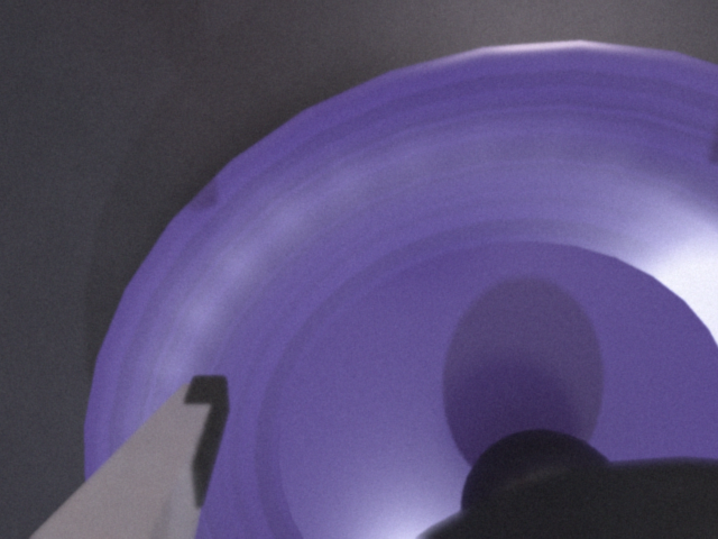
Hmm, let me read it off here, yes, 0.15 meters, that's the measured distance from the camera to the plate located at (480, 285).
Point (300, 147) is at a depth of 0.13 meters.
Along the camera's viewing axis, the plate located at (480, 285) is 0.15 meters out.
